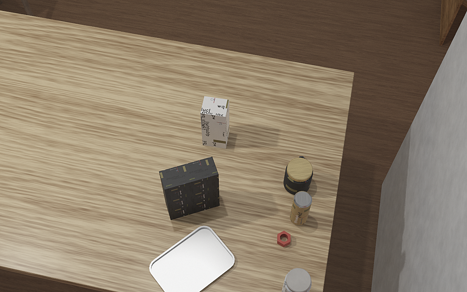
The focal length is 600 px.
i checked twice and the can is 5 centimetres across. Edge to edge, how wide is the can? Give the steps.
Physical size = 5.0 cm (given)
There's nothing to calculate: the width is 5.0 cm.
